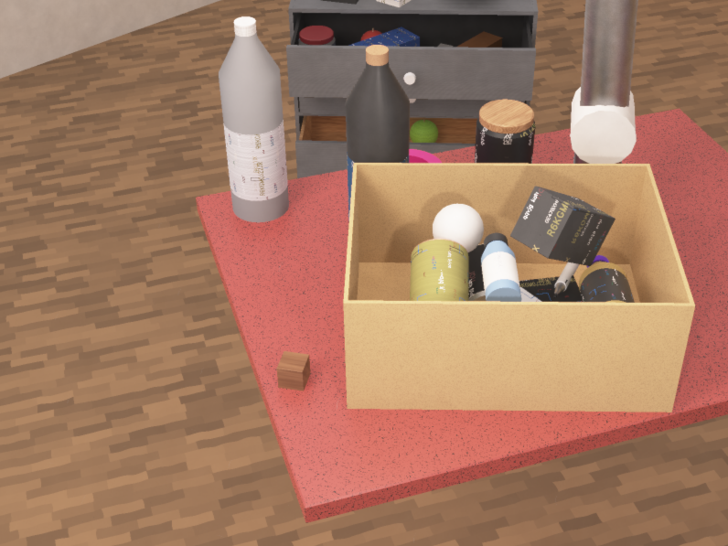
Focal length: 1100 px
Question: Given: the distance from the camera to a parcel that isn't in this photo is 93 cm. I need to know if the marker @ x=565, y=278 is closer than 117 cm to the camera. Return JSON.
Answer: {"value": false}

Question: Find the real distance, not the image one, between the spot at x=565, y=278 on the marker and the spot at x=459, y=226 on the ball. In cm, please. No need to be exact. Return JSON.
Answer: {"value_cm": 16}

